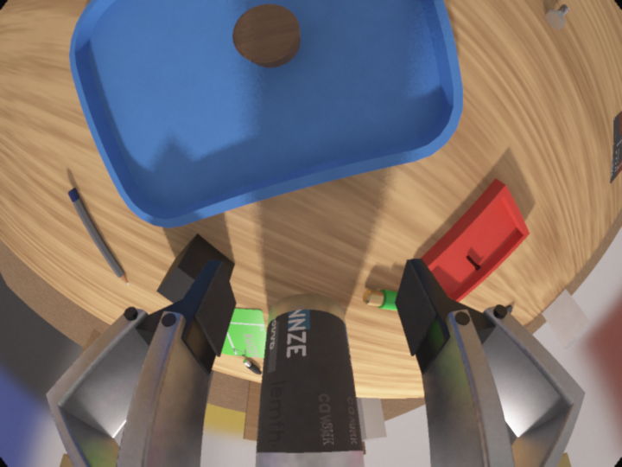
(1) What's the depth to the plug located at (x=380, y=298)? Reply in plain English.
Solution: The camera is separated from the plug located at (x=380, y=298) by 6.3 inches.
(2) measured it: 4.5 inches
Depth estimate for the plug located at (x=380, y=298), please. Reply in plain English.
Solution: Relative to the camera, the plug located at (x=380, y=298) sits at a depth of 4.5 inches.
